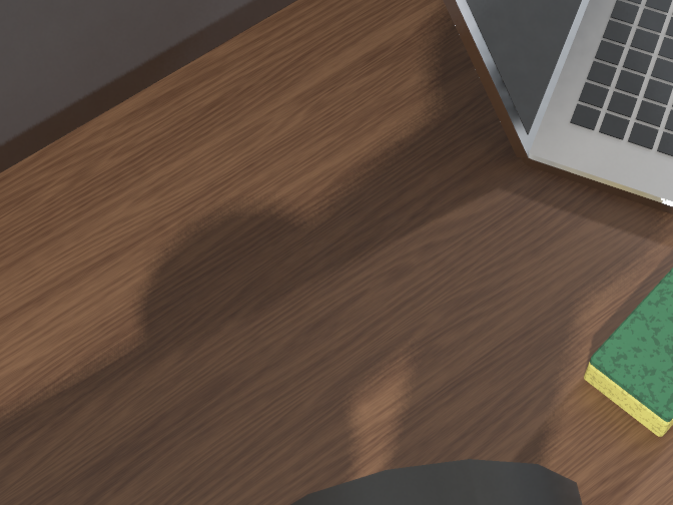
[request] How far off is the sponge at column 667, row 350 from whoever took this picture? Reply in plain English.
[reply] Close to 840 millimeters.
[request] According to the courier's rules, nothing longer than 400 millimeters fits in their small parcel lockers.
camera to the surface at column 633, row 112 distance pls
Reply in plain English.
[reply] Depth: 945 millimeters.
